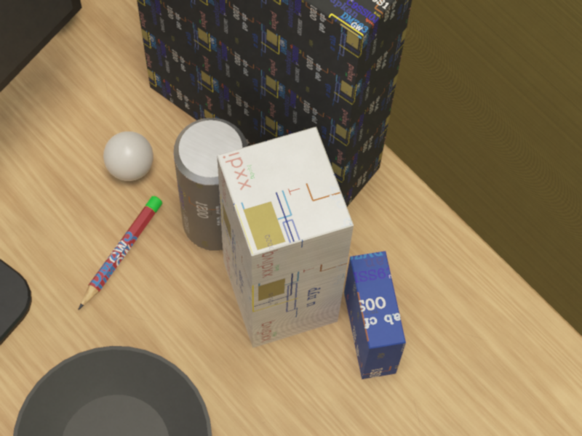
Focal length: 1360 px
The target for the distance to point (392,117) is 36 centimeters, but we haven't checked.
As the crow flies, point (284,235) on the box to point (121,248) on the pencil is 23.1 centimeters.
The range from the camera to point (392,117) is 190.7 centimeters.
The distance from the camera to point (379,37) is 86.3 centimeters.
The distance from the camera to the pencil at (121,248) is 106.5 centimeters.
